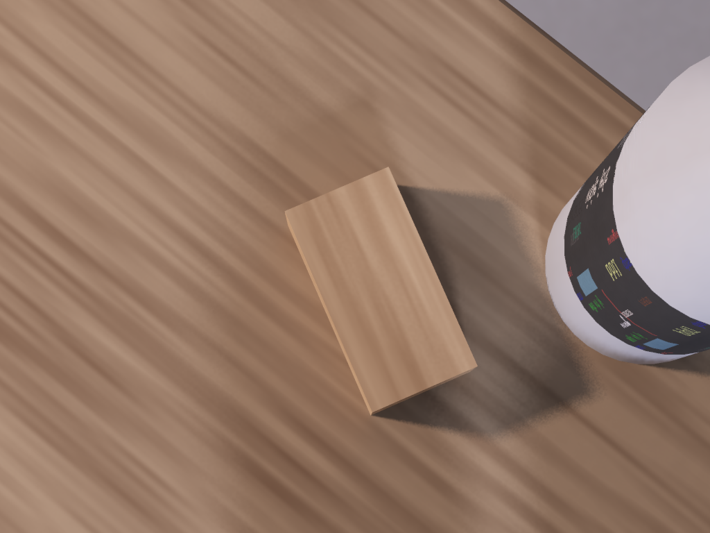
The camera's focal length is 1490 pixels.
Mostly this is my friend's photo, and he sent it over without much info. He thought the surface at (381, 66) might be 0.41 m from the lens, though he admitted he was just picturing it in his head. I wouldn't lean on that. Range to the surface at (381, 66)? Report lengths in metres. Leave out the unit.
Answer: 0.462
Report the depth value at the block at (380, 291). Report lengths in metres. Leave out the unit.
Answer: 0.426
